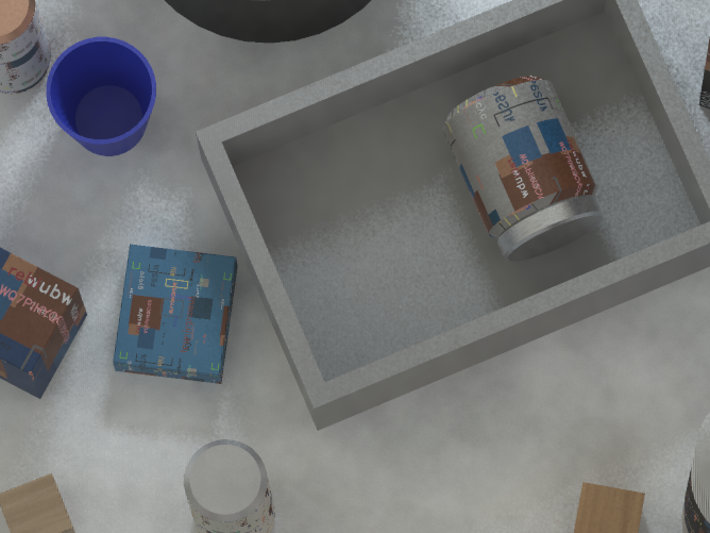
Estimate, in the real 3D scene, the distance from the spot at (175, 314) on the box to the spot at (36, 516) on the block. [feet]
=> roughly 0.5 feet
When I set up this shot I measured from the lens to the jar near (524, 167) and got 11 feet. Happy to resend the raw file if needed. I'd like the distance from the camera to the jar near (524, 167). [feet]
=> 11 feet
